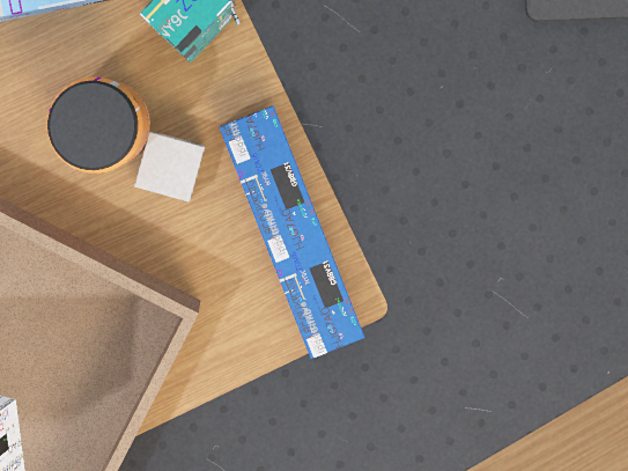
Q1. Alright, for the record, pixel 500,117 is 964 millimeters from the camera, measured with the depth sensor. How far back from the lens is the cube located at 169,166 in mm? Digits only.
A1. 920

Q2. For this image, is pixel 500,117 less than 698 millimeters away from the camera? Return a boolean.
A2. False

